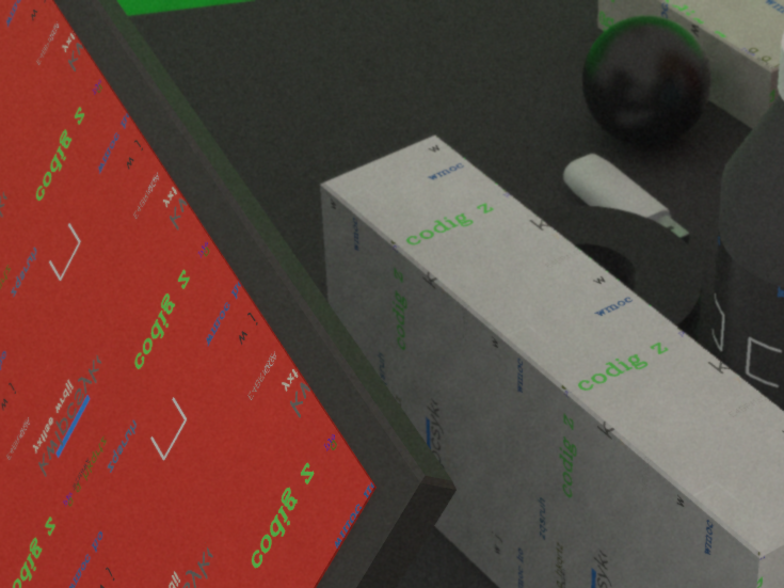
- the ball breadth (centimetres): 4
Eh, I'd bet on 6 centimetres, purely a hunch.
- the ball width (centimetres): 4
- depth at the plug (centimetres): 79
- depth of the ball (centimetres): 79
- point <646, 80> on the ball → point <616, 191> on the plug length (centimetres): 4
